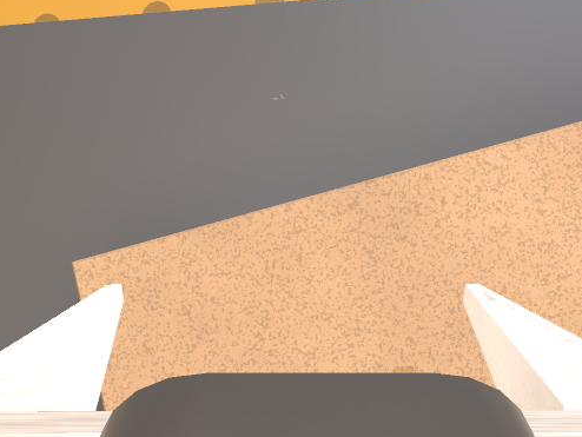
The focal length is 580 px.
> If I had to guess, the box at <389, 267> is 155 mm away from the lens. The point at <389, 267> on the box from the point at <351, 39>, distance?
95 mm
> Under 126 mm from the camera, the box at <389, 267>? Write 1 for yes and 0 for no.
0
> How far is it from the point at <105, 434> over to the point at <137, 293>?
95 mm
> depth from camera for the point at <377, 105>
225 mm
